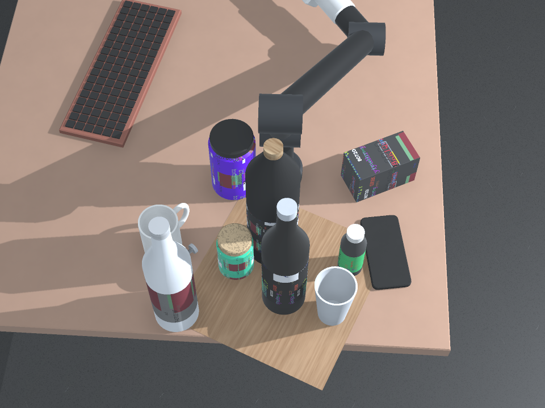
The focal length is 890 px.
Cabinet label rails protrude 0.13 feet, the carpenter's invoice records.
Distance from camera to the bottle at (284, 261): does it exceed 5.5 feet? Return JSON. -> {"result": false}
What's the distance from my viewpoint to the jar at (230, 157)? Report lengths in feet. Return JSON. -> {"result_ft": 5}
